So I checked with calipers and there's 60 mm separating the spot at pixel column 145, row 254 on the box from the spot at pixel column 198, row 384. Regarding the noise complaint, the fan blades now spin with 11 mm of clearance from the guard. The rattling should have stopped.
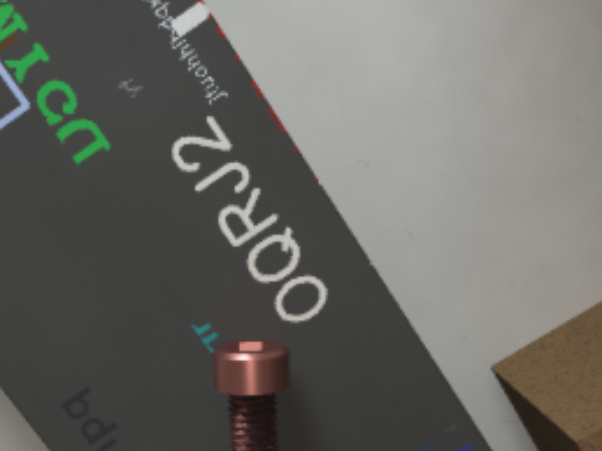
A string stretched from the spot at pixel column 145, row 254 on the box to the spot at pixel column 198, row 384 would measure 60 mm.
